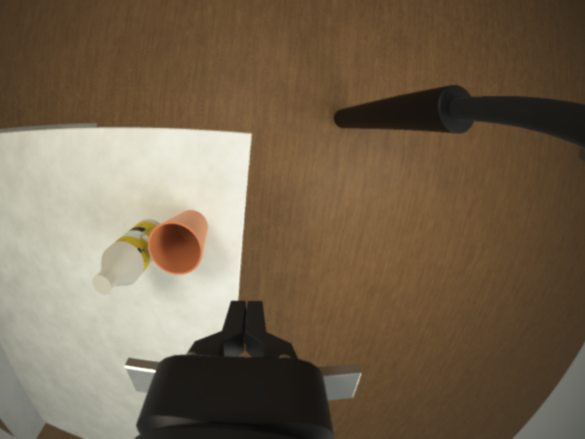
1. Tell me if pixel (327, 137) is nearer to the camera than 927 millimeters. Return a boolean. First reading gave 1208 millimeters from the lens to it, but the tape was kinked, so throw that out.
False.
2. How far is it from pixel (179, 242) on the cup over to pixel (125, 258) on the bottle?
Roughly 127 millimeters.
